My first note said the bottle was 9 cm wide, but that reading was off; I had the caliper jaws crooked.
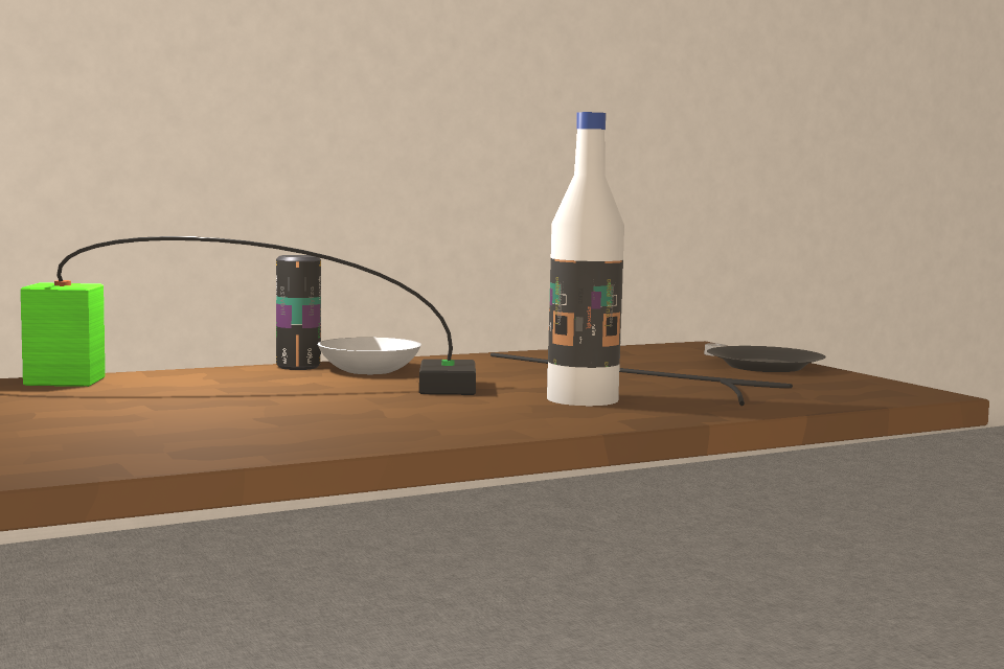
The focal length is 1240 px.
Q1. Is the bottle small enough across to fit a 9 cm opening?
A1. Yes

